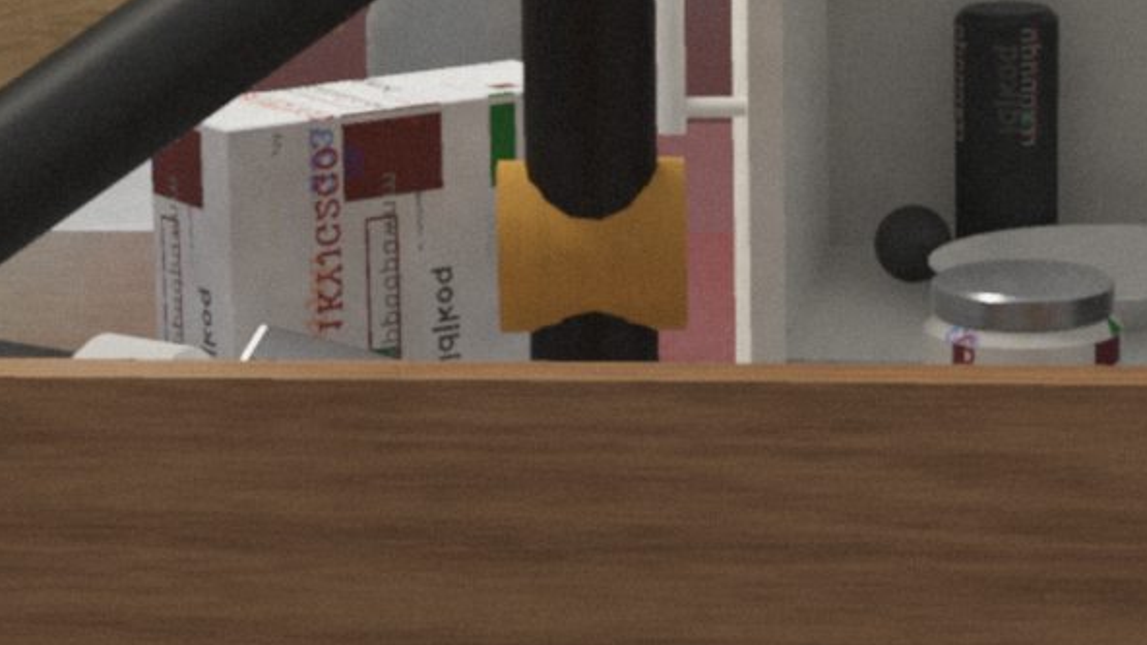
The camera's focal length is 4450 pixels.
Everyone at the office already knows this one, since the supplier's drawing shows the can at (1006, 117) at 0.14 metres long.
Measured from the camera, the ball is 2.7 metres away.
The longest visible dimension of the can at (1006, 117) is 0.14 metres.
